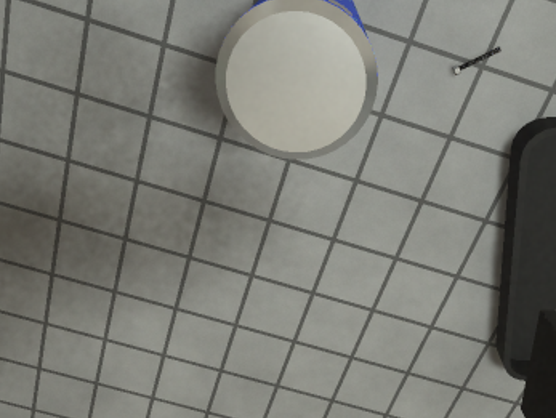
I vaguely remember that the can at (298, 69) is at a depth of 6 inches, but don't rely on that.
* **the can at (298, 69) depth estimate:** 7 inches
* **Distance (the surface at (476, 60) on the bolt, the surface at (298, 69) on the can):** 6 inches
